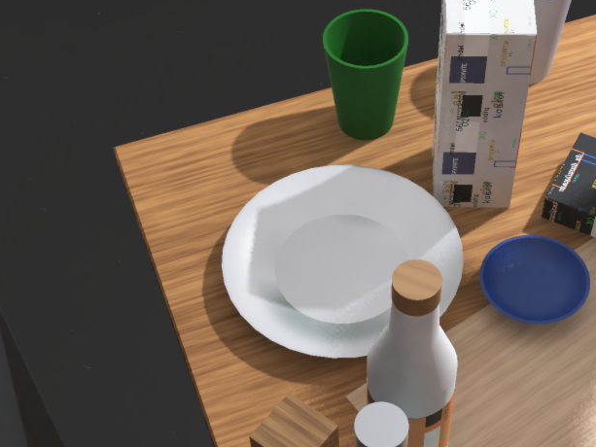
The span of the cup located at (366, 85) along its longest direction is 11.6 cm.
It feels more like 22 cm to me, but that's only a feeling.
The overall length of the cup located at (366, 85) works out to 11.6 cm.
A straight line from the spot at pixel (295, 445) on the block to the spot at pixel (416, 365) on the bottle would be 14.8 cm long.
